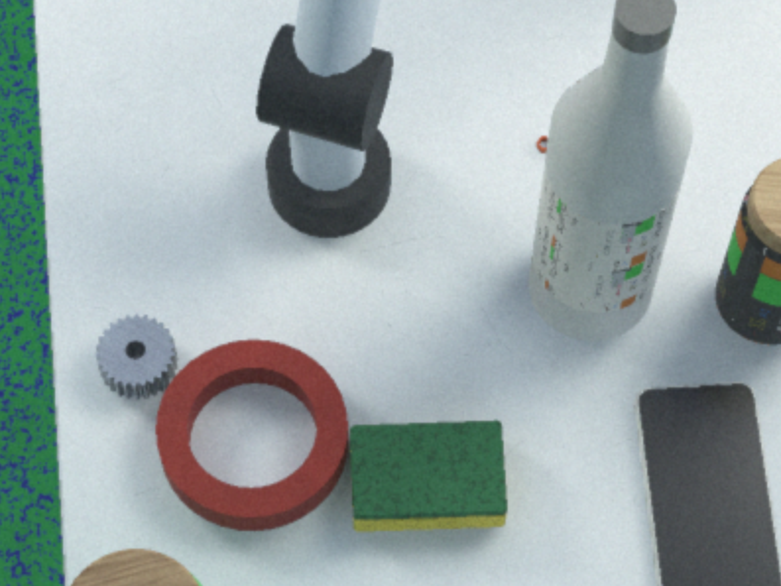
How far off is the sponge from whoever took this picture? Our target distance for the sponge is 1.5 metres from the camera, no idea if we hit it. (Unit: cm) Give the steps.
Real size ≈ 8.7 cm
Edges: (353, 478), (504, 473)
Size in the image = √((504 - 353)² + (478 - 473)²) = 151 px
Focal length ≈ 2150 px
Distance from the camera = focal length × real size / size in the image = 2150 × 8.7 / 151 = 123.9 cm
